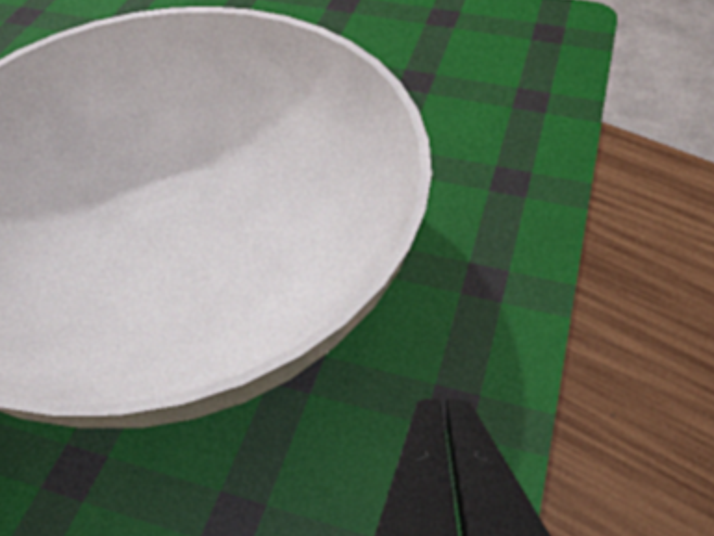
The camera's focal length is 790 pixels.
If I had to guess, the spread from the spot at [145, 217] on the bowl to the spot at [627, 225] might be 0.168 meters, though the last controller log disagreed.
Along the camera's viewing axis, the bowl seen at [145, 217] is 0.297 meters out.
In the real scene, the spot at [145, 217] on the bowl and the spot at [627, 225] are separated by 0.181 meters, point to point.
